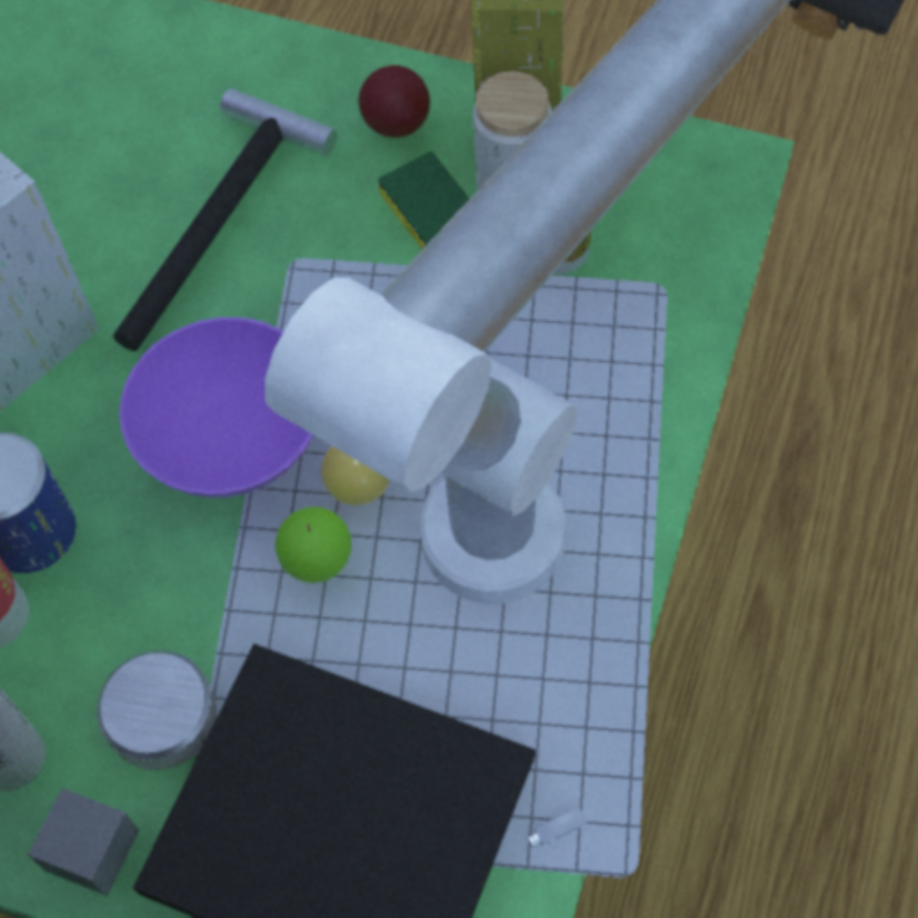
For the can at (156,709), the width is 0.08 metres.
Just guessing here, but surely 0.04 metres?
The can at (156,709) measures 0.08 metres across.
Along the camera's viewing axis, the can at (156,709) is 1.24 metres out.
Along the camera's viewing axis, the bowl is 1.4 metres out.
